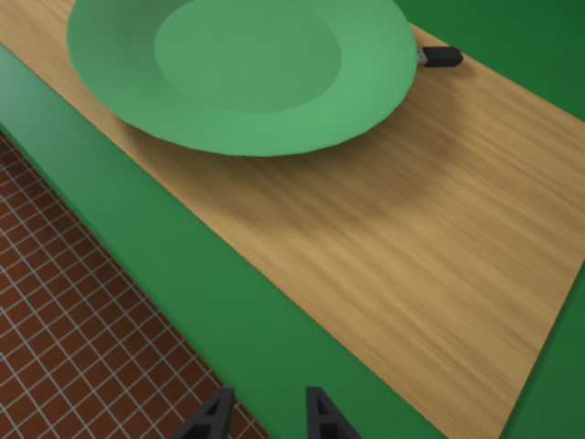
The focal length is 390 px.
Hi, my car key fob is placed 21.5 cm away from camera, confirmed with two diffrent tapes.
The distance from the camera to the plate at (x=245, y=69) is 28.2 cm.
